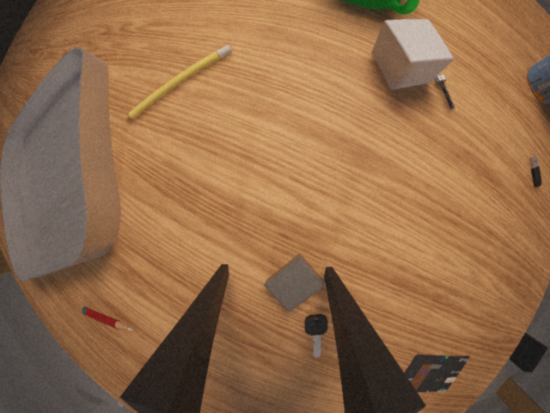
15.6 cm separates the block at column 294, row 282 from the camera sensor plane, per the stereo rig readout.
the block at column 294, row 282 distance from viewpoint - 15.6 cm
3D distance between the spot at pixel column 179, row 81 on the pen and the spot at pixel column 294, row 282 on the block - 19.7 cm
